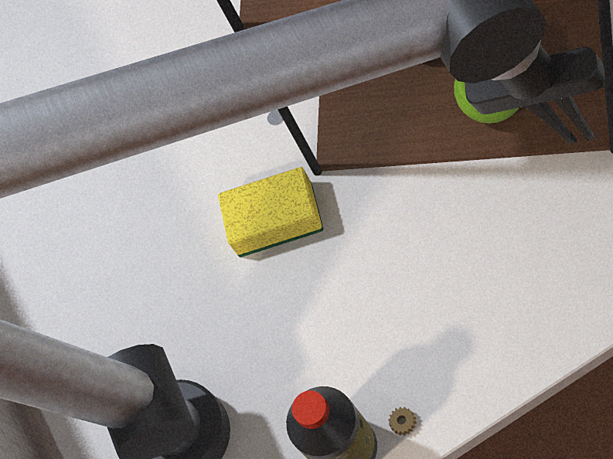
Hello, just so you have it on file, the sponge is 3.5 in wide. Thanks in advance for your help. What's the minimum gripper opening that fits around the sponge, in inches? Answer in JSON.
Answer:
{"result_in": 3.5}
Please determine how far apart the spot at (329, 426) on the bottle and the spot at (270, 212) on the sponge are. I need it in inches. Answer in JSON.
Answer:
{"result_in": 13.9}
